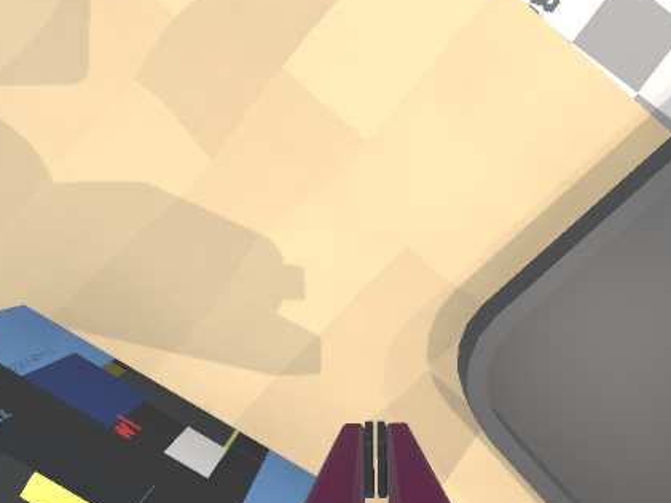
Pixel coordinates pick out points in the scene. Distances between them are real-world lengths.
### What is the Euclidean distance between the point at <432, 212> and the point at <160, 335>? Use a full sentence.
A string stretched from the point at <432, 212> to the point at <160, 335> would measure 104 mm.

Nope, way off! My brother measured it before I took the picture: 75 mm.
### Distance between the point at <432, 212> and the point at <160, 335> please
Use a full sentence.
A straight line from the point at <432, 212> to the point at <160, 335> would be 75 mm long.

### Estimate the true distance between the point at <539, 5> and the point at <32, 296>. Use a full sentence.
Taking depth into account, the point at <539, 5> and the point at <32, 296> are 146 mm apart.

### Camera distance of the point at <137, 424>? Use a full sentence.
The distance from the camera to the point at <137, 424> is 131 mm.

